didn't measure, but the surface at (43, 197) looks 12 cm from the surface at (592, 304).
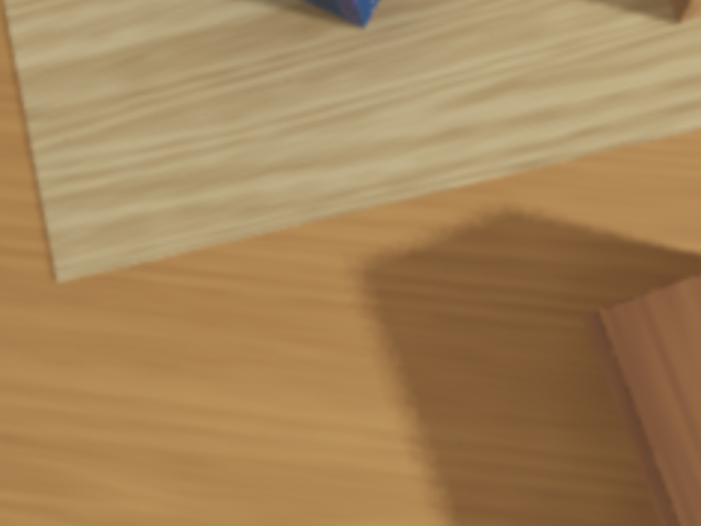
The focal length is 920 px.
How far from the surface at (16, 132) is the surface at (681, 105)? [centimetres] 18.9
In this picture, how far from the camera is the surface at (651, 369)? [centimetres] 21.1
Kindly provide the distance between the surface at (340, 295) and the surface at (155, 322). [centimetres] 5.4
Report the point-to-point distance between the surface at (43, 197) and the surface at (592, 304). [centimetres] 16
